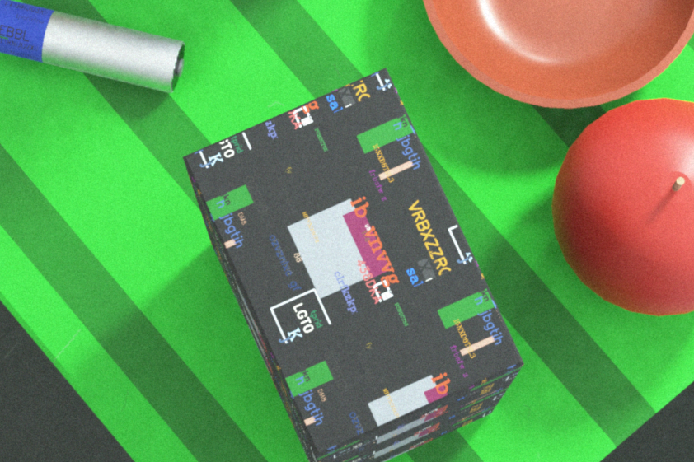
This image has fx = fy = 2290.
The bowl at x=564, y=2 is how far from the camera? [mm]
The bowl at x=564, y=2 sits about 799 mm away.
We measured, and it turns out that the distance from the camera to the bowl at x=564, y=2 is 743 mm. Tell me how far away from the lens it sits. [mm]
The depth is 743 mm.
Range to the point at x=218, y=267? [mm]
The depth is 731 mm.
